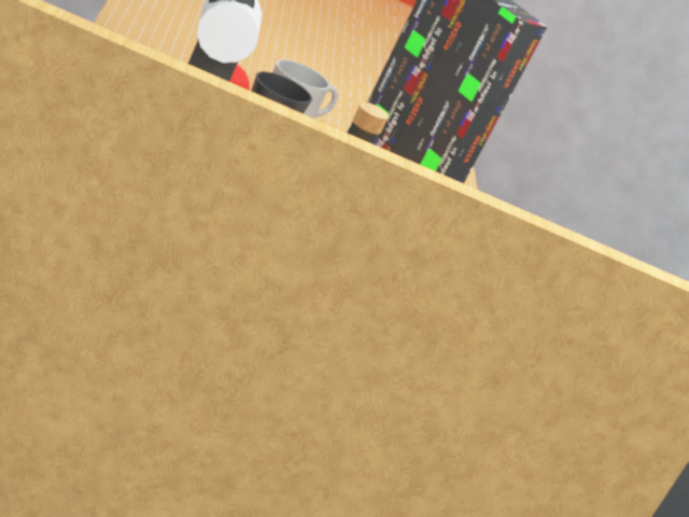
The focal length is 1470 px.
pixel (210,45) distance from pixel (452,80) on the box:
39.9 cm.
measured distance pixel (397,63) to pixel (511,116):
199.9 cm.
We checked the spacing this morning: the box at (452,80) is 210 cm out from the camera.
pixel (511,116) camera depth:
413.6 cm.
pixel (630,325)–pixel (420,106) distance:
101 cm.
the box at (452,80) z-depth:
210 cm.
